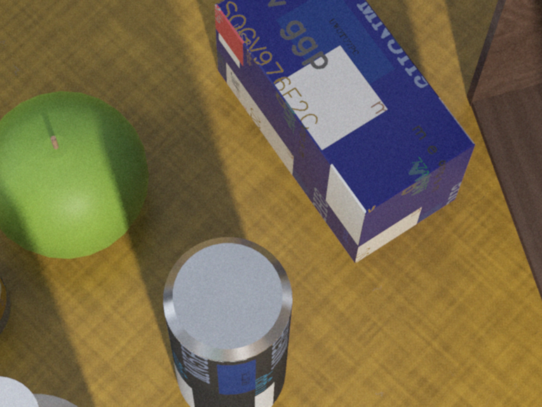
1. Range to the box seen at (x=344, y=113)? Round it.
about 73 centimetres
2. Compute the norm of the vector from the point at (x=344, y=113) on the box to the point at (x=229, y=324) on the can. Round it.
about 14 centimetres
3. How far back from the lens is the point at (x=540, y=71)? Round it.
about 79 centimetres
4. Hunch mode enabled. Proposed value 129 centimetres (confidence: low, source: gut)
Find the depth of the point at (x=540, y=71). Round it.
about 79 centimetres
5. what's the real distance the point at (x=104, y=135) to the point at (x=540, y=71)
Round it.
about 23 centimetres
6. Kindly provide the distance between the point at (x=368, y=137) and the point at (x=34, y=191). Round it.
about 16 centimetres
